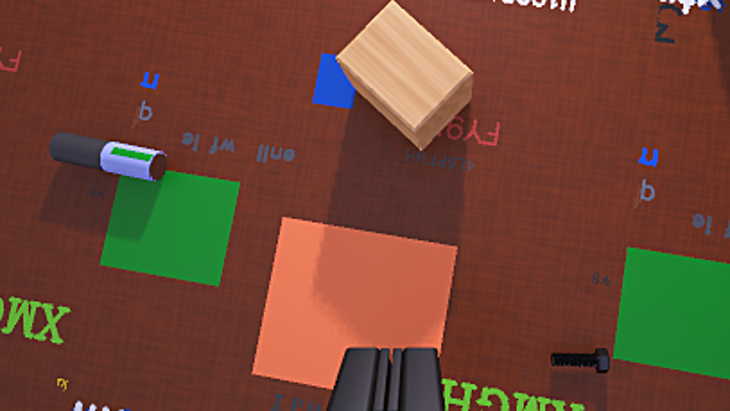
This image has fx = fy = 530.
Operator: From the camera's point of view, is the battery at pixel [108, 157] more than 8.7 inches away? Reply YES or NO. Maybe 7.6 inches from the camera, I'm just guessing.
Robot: YES
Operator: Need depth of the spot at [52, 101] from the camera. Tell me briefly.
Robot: 11.2 inches.
